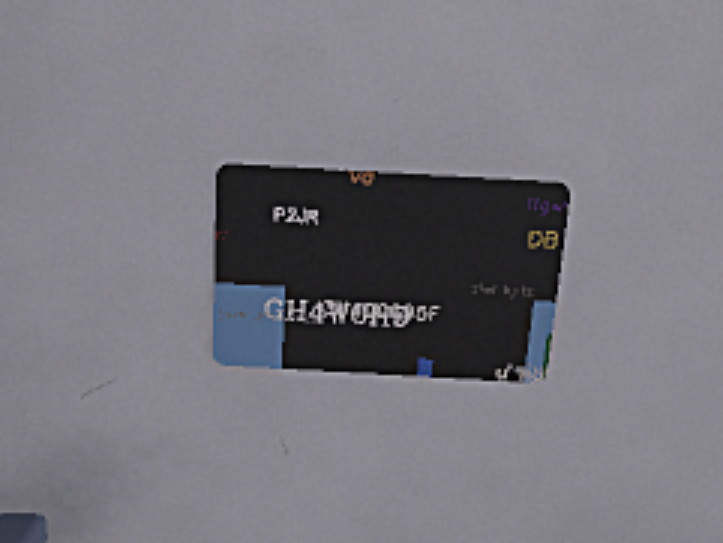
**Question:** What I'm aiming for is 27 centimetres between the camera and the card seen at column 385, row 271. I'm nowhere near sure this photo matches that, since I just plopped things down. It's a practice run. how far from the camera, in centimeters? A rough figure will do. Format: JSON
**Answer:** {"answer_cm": 22}

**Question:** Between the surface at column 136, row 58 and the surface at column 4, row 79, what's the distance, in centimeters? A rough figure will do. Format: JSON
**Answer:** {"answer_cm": 3}

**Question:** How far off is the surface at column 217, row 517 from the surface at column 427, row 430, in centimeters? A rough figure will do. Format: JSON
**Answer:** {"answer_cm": 6}

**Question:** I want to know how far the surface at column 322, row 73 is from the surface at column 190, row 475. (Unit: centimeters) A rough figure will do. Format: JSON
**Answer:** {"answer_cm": 12}

